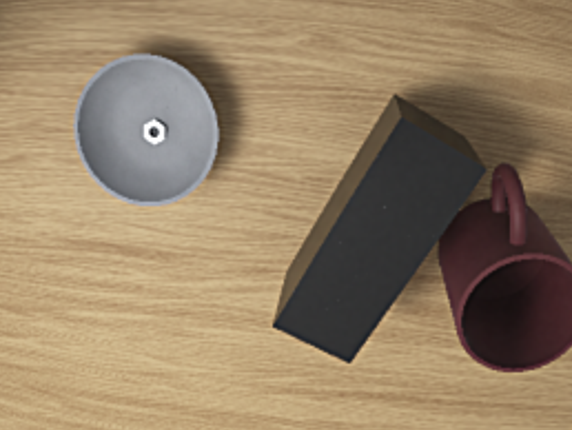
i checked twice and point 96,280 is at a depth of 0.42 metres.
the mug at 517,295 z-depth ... 0.37 metres.
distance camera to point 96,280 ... 0.42 metres.
